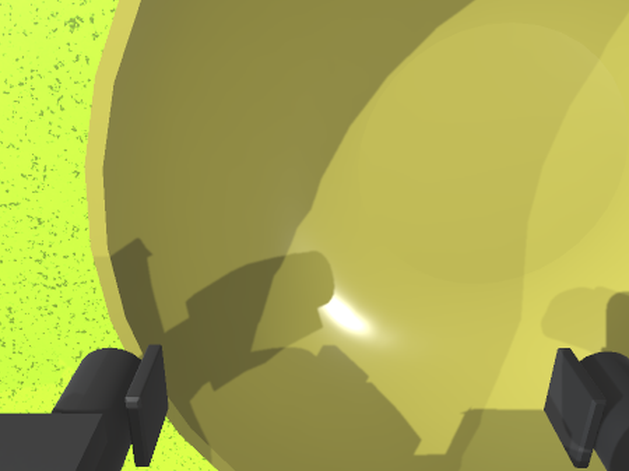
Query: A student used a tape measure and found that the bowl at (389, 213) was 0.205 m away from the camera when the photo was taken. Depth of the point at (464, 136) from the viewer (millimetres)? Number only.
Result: 194
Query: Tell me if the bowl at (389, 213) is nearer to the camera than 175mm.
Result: no
